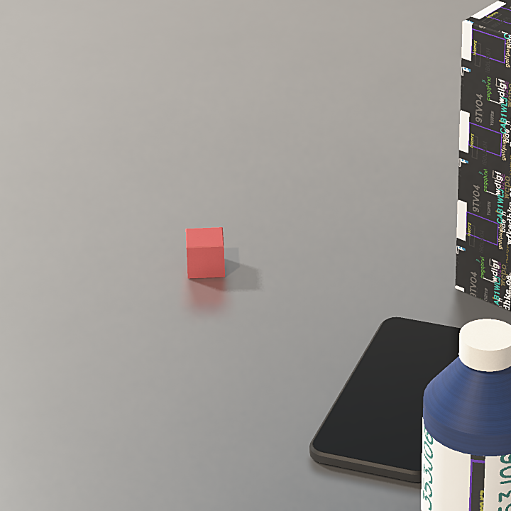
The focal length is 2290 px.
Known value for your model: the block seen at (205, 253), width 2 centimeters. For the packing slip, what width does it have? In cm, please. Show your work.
Actual size = 2.0 cm (from the question)
So the width is 2.0 cm.
